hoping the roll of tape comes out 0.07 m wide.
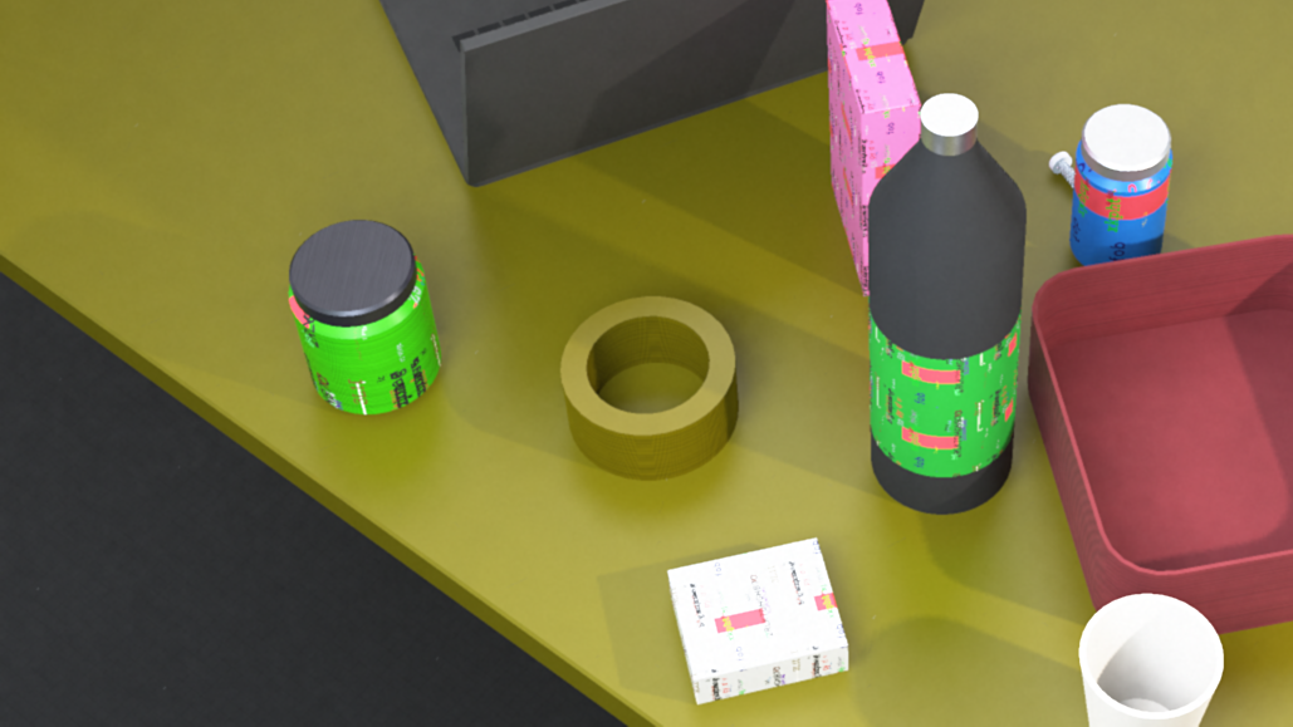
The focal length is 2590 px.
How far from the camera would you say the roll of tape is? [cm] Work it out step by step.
Physical size ~ 10.5 cm
Edge pixels: (565, 399), (736, 377)
Apparent size = sqrt((736 - 565)**2 + (399 - 377)**2) = 172 px
Depth = focal length * physical size / apparent size = 2590 * 10.5 / 172 = 158.1 cm
